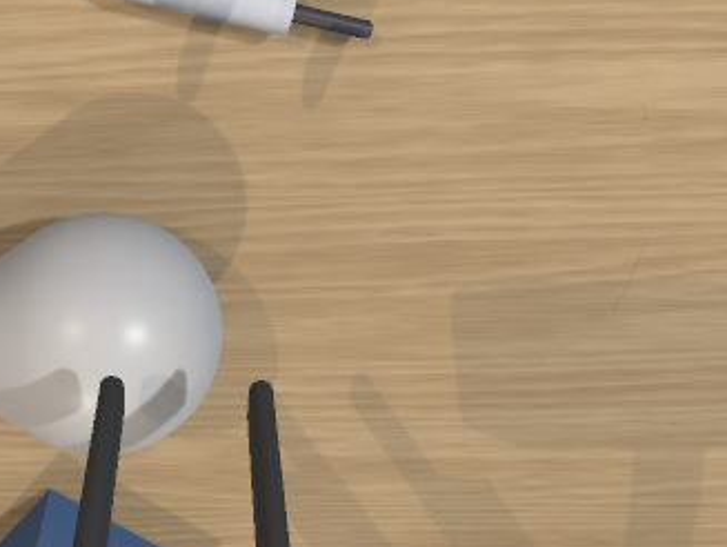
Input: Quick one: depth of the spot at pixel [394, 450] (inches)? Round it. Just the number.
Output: 10
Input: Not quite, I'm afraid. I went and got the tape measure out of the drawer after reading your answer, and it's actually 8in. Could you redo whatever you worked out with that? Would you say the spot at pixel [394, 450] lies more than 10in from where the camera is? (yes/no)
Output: No
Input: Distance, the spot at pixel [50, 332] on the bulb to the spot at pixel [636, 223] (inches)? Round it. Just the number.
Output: 5
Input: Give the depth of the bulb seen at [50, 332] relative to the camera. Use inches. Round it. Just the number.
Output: 5
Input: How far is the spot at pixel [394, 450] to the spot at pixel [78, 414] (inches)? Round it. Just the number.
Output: 4
